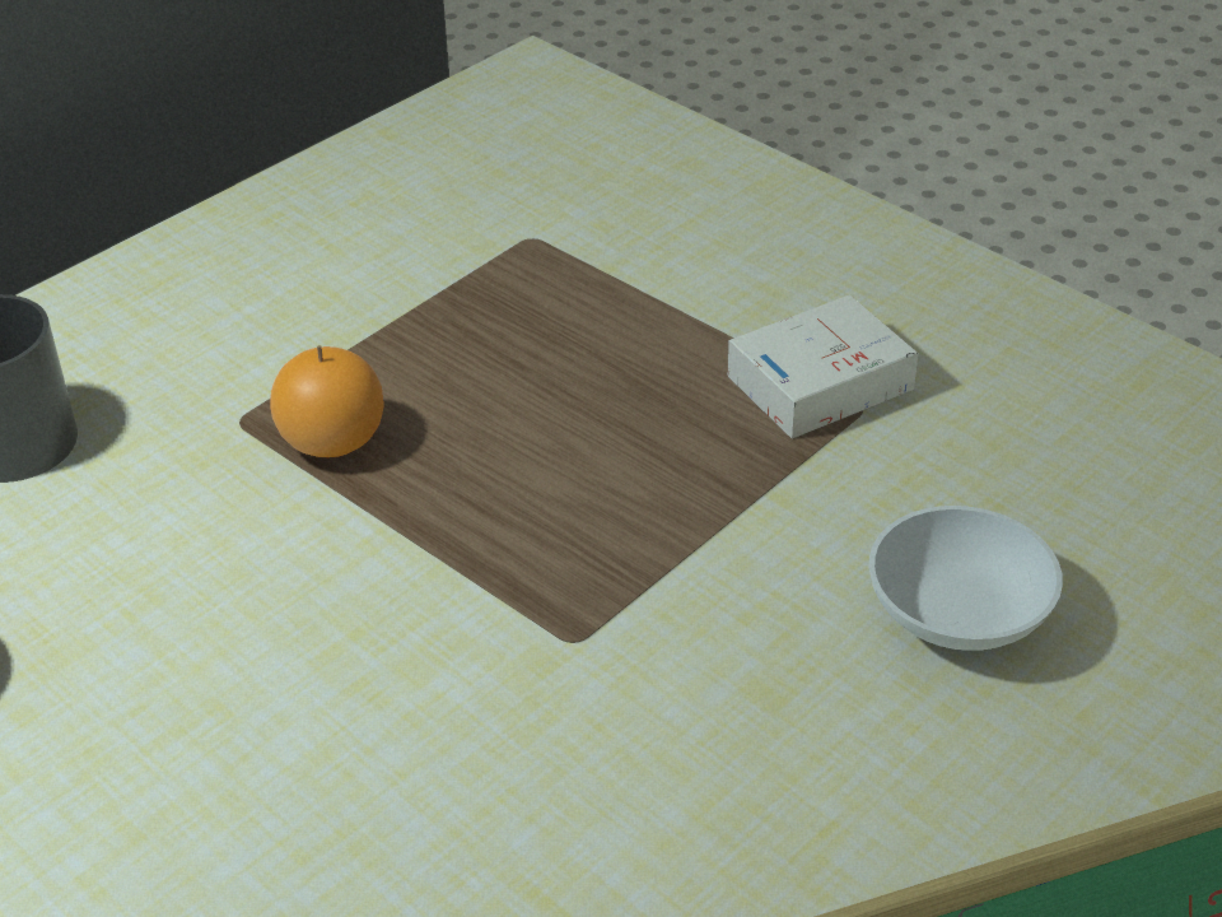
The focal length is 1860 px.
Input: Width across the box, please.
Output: 94 mm
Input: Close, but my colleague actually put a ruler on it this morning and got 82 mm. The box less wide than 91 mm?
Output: yes
